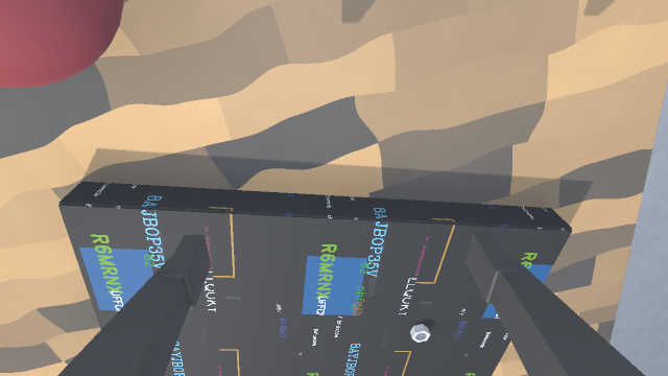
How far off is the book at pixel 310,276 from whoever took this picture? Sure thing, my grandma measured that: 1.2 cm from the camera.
That 1.2 cm doesn't fit this picture. I'd estimate 18.9 cm.
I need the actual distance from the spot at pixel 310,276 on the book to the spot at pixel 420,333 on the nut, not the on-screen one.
~8.3 cm
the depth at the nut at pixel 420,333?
~21.9 cm
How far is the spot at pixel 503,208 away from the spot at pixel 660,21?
~10.4 cm
